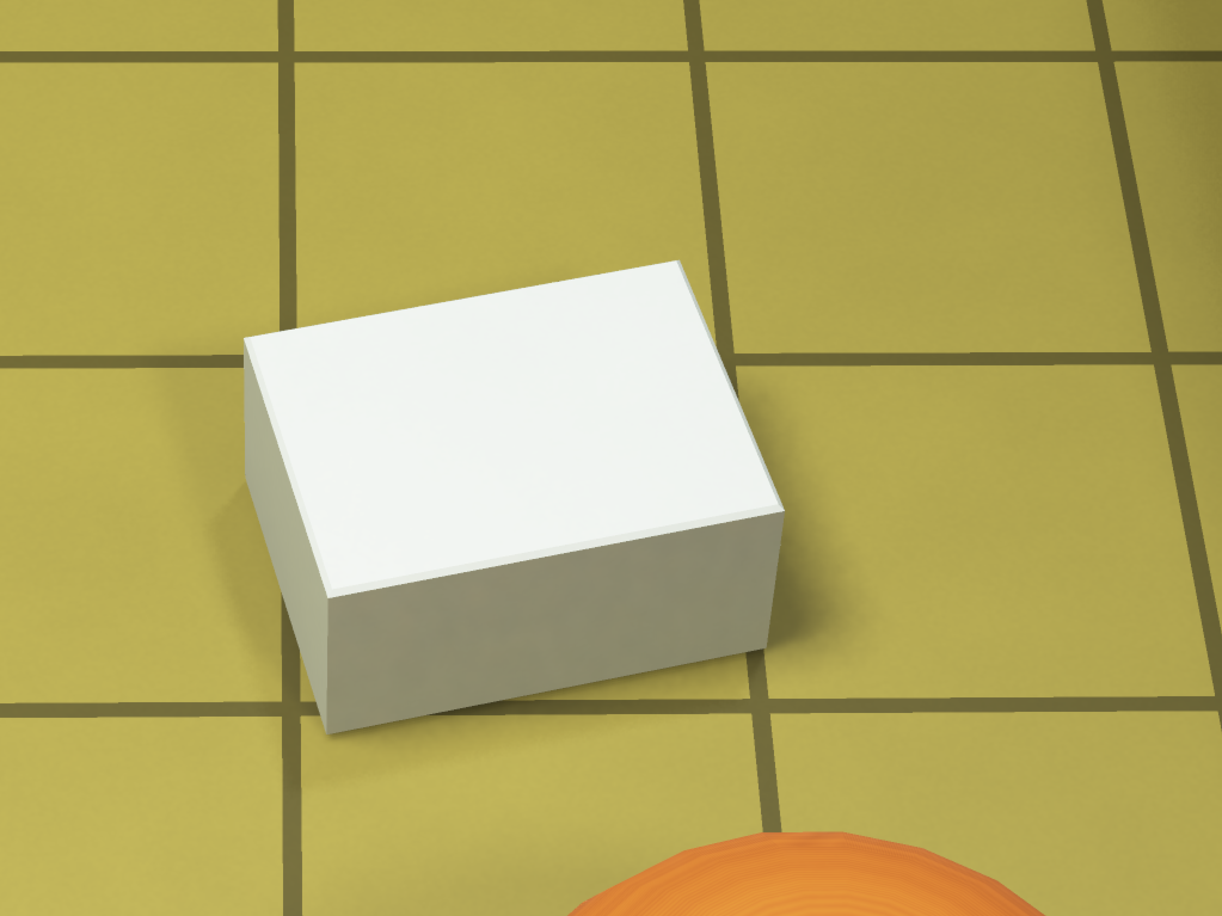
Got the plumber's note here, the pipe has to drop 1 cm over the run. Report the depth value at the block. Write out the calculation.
Real size ≈ 5.3 cm
Edges: (265, 540), (755, 443)
Size in pixels = √((755 − 265)² + (540 − 443)²) = 500 px
Focal length ≈ 4300 px
Depth = focal length × real size / size in pixels = 4300 × 5.3 / 500 = 45.6 cm
